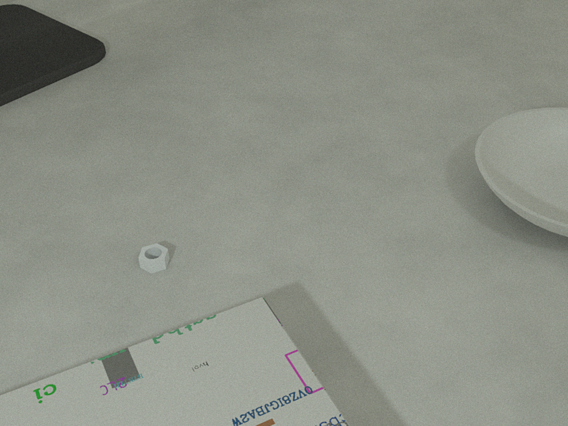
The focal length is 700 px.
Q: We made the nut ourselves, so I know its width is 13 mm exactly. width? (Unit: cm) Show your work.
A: True span = 1.3 cm (from the question)
So the width is 1.3 cm.
